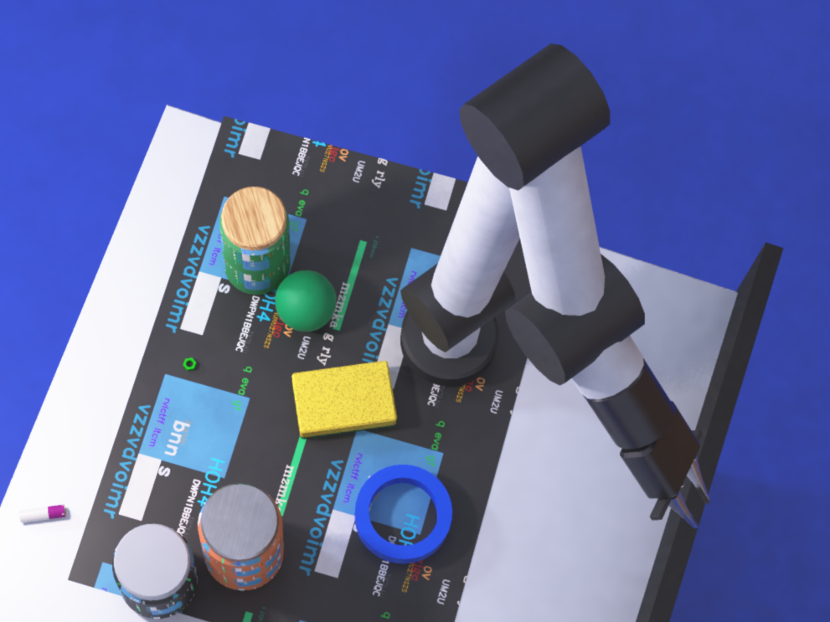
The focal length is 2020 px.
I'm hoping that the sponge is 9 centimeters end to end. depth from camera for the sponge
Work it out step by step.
Real size ≈ 10.8 cm
Endpoints: (296, 406), (392, 393)
Size in pixels = √((392 - 296)² + (406 - 393)²) = 97 px
Distance from the camera = focal length · real size / size in pixels = 2020 · 10.8 / 97 = 224.9 cm
